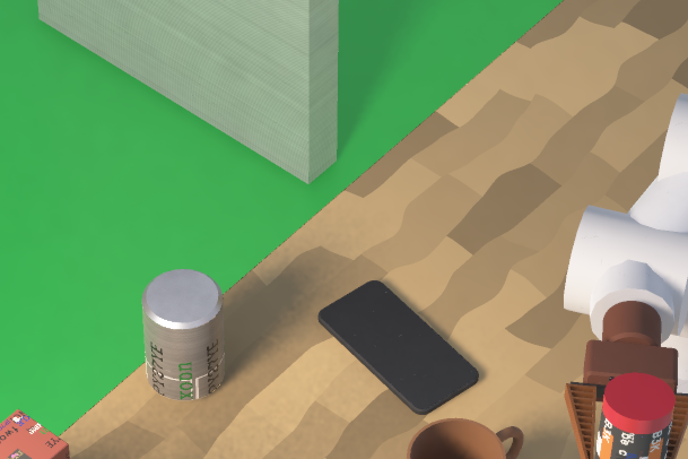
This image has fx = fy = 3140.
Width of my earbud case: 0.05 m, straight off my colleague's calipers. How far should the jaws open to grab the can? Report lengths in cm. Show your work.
Distance ≈ 288.8 cm
Endpoints: (144, 336), (223, 334)
Size in pixels = √((223 - 144)² + (336 - 334)²) = 79 px
Actual size = distance × size in pixels / focal length = 288.8 × 79 / 3140 = 7.3 cm
